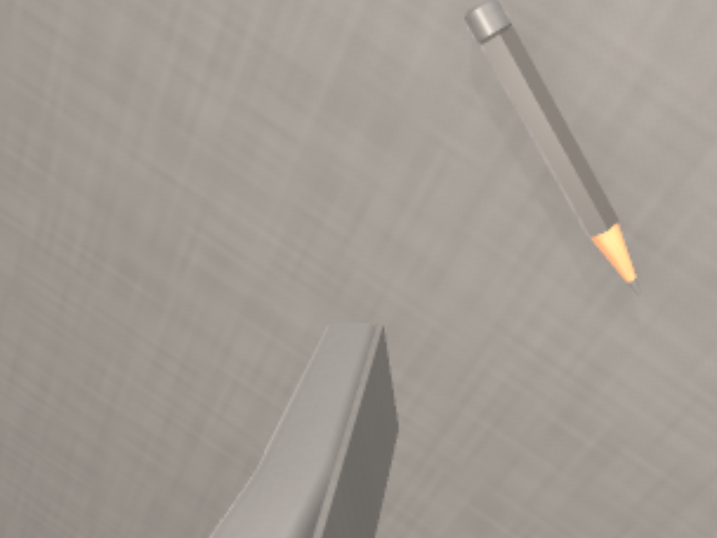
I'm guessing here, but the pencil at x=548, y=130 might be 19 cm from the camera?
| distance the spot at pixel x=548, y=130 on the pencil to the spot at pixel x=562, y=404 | 8.9 cm |
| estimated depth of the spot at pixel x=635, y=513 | 21.1 cm |
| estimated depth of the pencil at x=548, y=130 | 16.3 cm |
